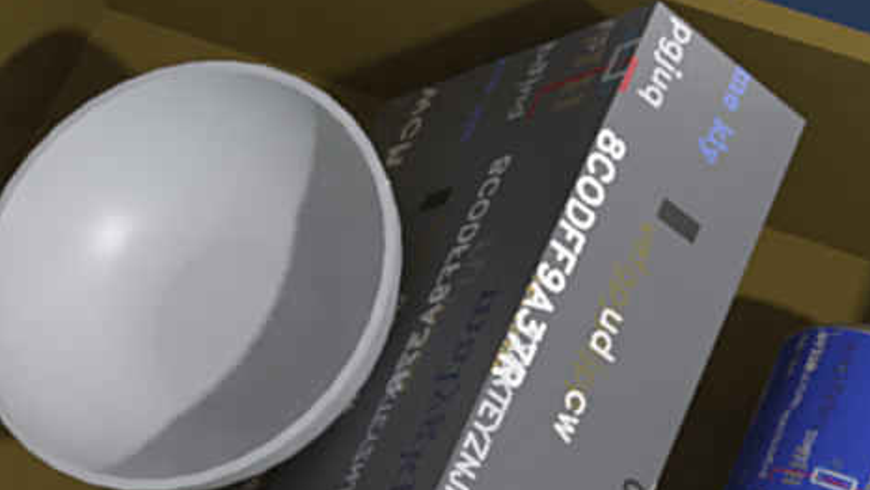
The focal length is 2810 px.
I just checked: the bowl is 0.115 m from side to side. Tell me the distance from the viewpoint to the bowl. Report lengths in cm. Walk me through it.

Physical span ≈ 11.5 cm, as given
Edge pixels: (25, 443), (350, 118)
Span in pixels = √((350 − 25)² + (443 − 118)²) = 460 px
Depth = focal length × physical span ÷ span in pixels = 2810 × 11.5 ÷ 460 = 70.2 cm
